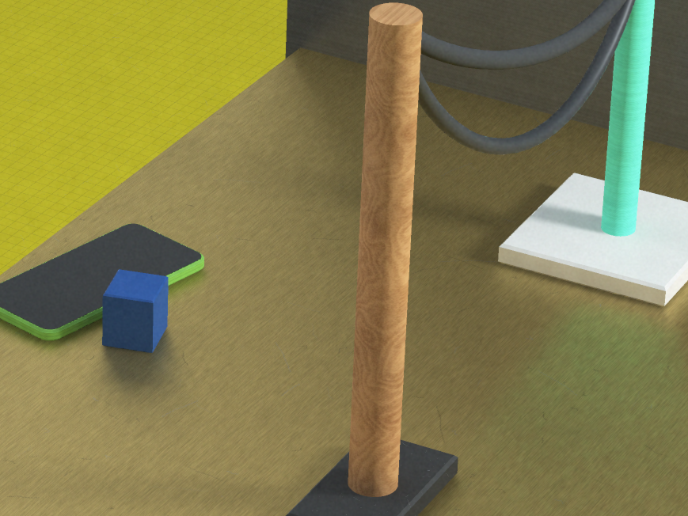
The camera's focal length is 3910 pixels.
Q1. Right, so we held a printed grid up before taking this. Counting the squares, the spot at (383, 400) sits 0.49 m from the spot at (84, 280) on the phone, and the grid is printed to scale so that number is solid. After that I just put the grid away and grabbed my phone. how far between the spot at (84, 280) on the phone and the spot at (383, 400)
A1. 0.49 m

